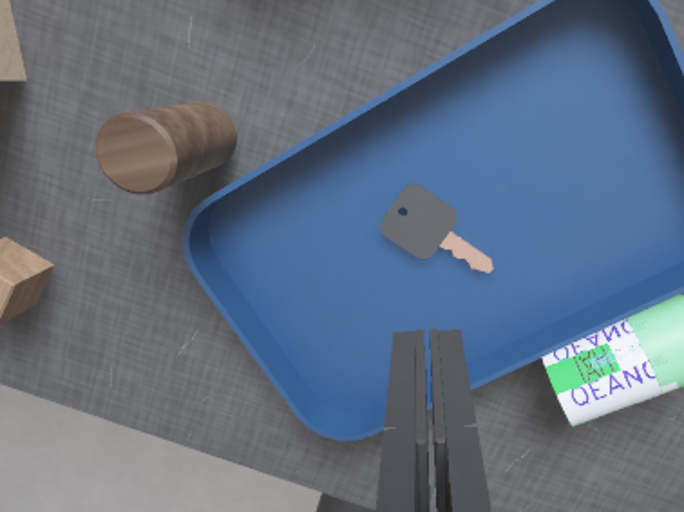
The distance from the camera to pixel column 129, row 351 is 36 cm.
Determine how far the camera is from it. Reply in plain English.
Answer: The camera is separated from pixel column 129, row 351 by 36 cm.
